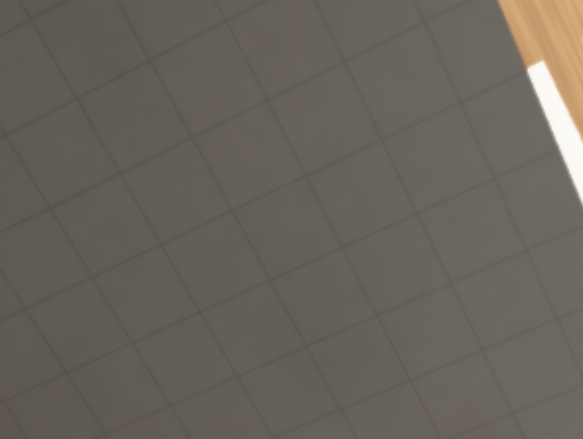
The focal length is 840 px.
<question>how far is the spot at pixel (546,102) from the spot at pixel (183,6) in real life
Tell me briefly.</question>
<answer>roughly 7.7cm</answer>
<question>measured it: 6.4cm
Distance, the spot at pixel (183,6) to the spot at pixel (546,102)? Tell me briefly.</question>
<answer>According to the information above, 6.4cm.</answer>
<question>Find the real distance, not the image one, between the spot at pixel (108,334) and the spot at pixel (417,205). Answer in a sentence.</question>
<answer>I get 6.4cm.</answer>
